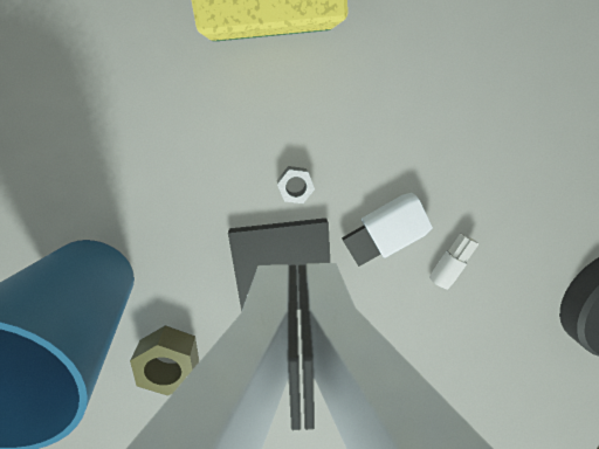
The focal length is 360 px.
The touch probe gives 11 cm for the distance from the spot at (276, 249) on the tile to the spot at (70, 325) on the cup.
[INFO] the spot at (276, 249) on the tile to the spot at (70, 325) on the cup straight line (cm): 11
